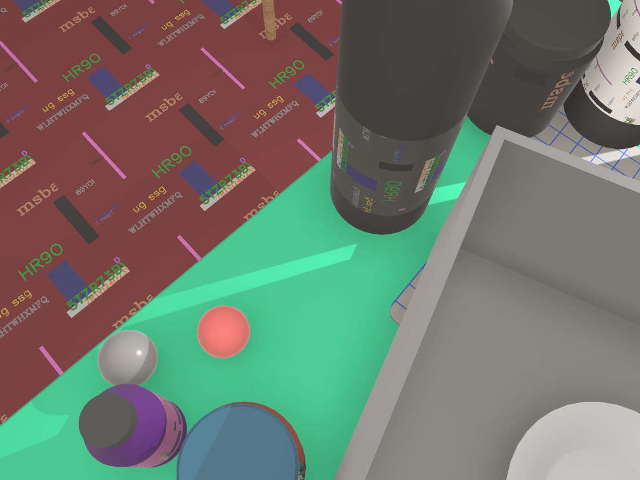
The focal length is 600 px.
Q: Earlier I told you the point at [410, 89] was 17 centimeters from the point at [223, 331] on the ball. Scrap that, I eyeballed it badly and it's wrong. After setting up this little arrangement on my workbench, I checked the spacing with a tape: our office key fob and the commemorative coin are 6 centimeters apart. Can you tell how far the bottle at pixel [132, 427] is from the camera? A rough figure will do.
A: The camera sees the bottle at pixel [132, 427] at a depth of 35 centimeters.
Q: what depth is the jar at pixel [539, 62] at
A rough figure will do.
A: The range from the camera to the jar at pixel [539, 62] is 44 centimeters.
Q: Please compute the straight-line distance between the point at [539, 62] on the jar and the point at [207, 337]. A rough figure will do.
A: The Euclidean distance from the point at [539, 62] on the jar to the point at [207, 337] measures 32 centimeters.
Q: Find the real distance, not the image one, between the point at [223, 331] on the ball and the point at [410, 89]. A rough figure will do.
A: Between the point at [223, 331] on the ball and the point at [410, 89], the distance is 22 centimeters.
